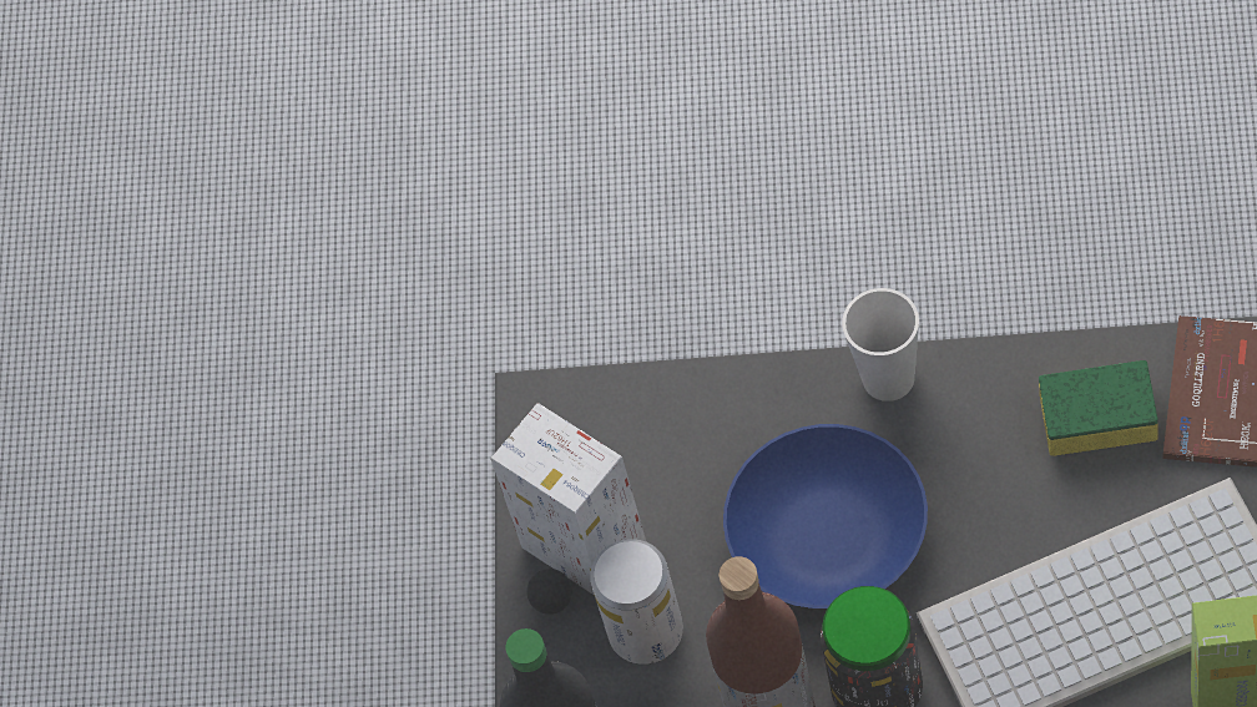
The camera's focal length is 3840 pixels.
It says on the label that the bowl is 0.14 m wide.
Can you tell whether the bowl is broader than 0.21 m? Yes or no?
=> no
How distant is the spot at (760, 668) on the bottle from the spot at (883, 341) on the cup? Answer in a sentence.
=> Measured point to point, the spot at (883, 341) on the cup and the spot at (760, 668) on the bottle are 0.34 m apart.
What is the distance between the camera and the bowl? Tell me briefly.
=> The camera depth at the bowl is 2.67 m.
